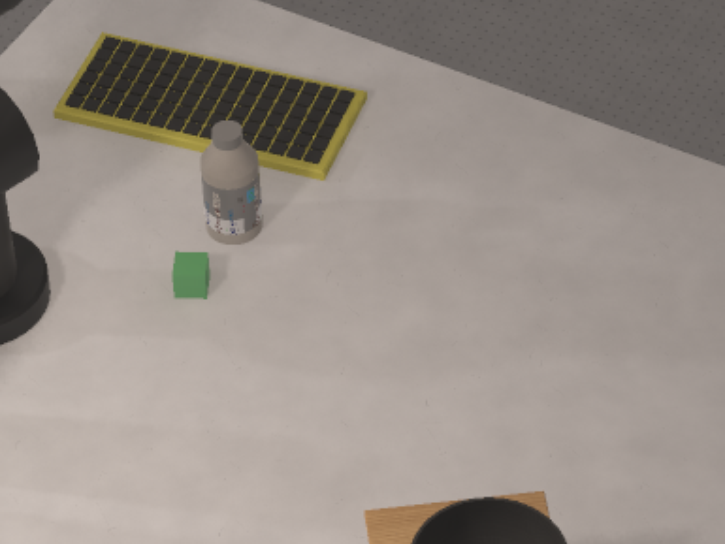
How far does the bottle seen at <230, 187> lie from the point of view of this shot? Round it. About 3 m
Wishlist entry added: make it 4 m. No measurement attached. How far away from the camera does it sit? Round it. About 3 m
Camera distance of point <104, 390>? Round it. About 2.9 m
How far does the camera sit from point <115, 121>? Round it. About 3.2 m
